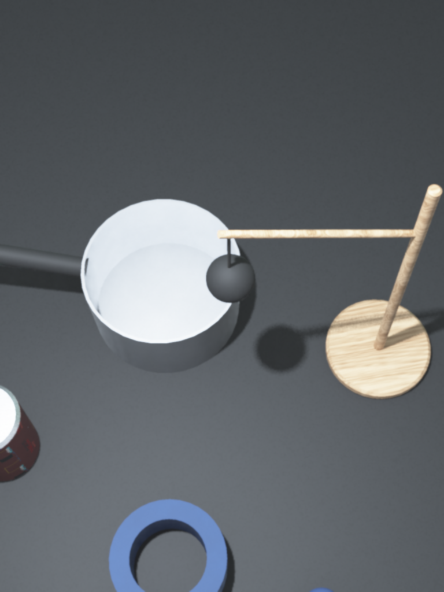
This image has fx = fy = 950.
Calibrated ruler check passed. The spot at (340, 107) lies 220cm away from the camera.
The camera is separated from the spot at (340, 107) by 220cm.
